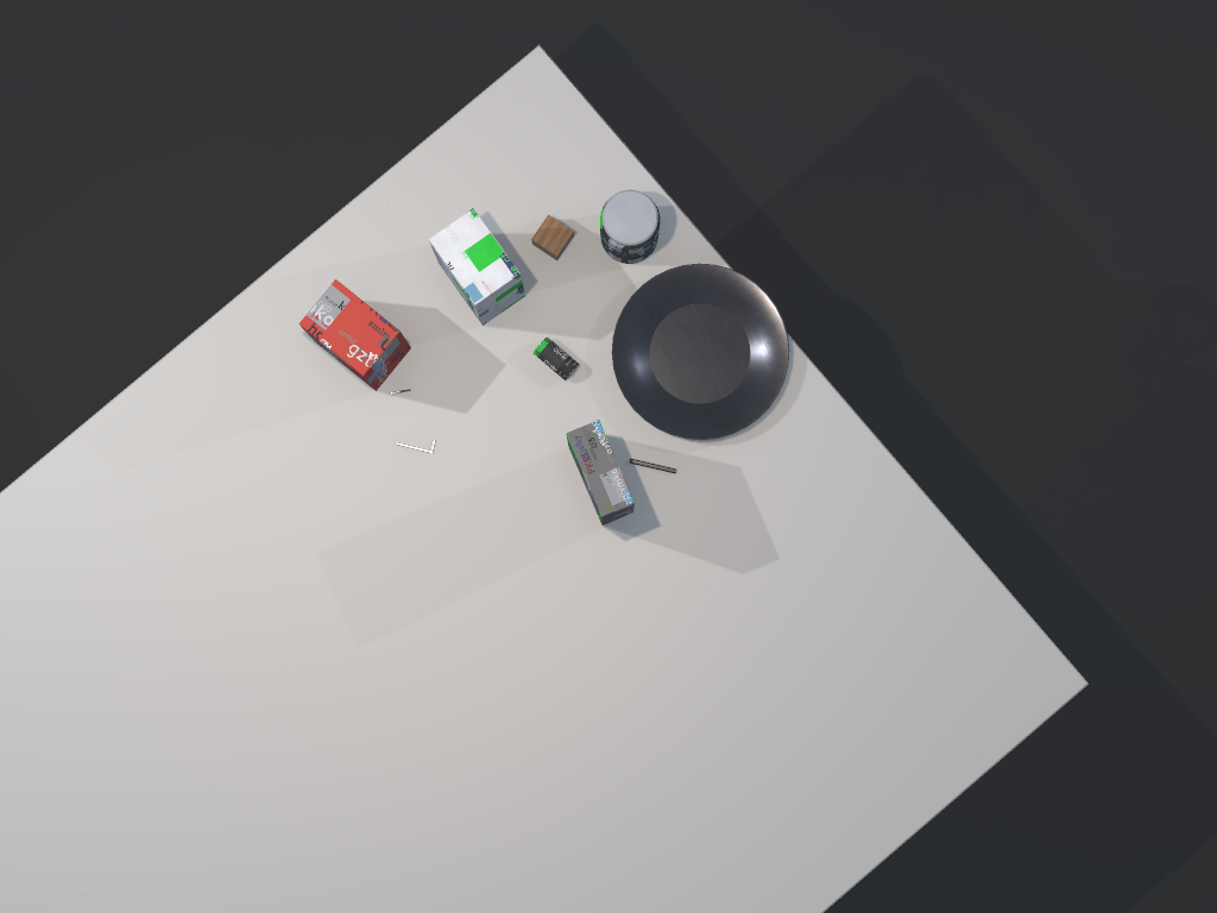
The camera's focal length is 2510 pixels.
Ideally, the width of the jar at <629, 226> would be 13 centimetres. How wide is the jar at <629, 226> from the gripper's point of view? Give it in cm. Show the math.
Depth ≈ 286.6 cm
Endpoints: (600, 227), (659, 227)
Size in the image = 659 - 600 = 59 px
Real size = depth × size in the image / focal length = 286.6 × 59 / 2510 = 6.7 cm
